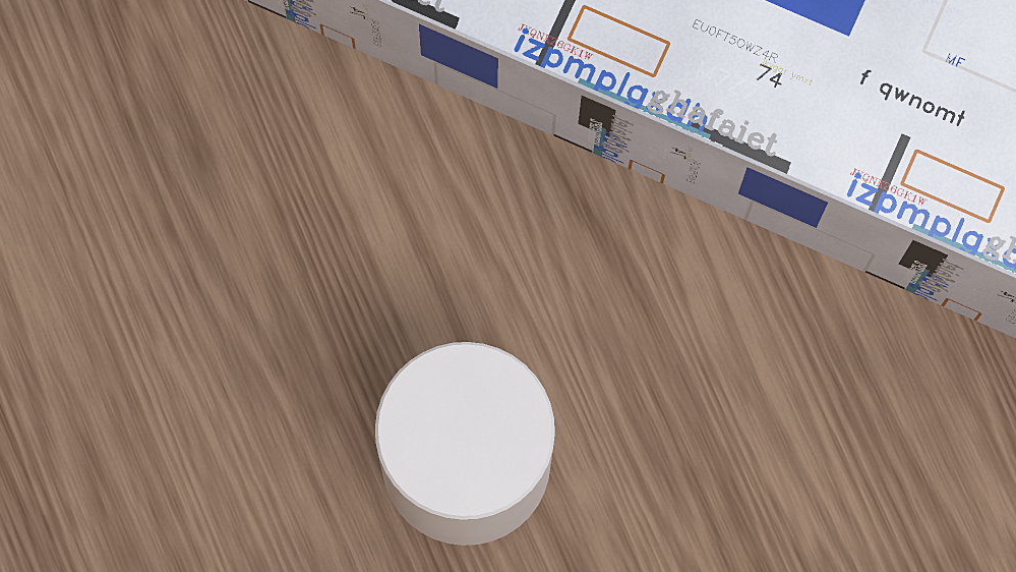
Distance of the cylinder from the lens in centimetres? 75.3 cm.
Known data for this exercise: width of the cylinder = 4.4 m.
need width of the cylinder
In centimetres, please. 4.4 m can't be right. It looks like about 4.4 cm.
